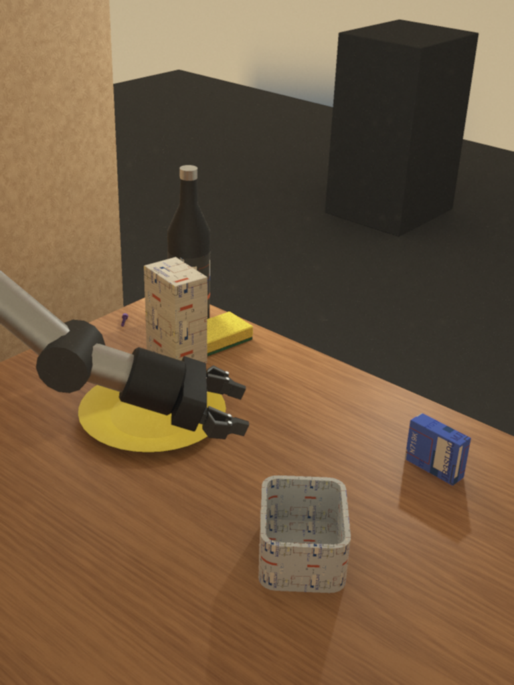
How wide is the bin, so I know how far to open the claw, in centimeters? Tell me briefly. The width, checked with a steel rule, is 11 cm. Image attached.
According to the information above, 11 cm.
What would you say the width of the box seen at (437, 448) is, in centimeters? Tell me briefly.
9.3 cm
